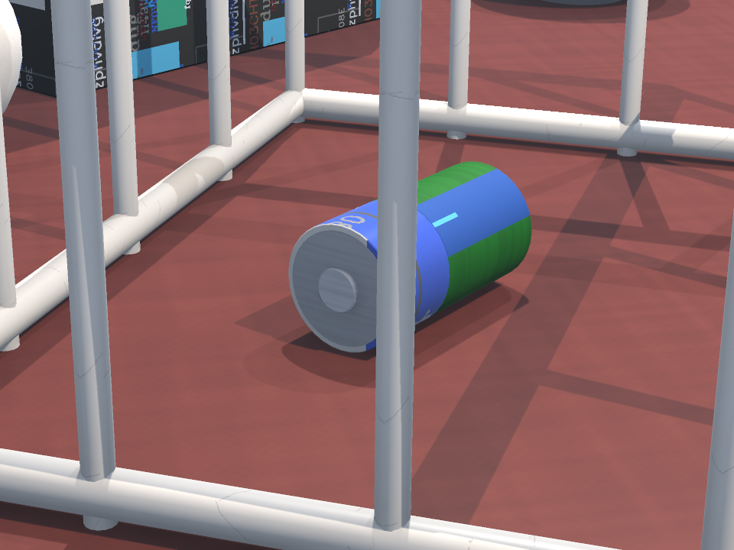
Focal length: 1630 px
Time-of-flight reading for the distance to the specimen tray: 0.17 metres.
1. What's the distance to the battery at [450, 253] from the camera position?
about 0.319 metres
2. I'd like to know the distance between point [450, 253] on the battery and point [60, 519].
about 0.099 metres
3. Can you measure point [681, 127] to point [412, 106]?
about 0.23 metres
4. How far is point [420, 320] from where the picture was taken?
about 0.32 metres
